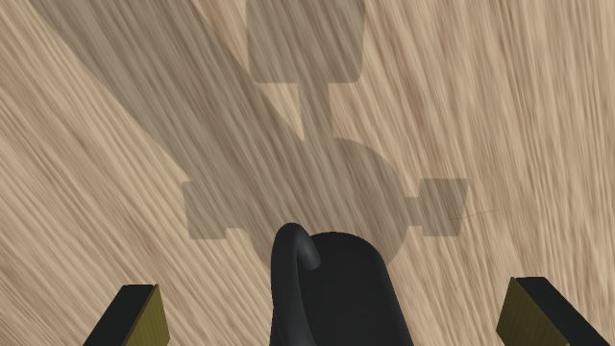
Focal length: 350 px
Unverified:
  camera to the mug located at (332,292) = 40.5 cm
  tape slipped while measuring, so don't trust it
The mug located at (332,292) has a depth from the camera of 15.8 cm.
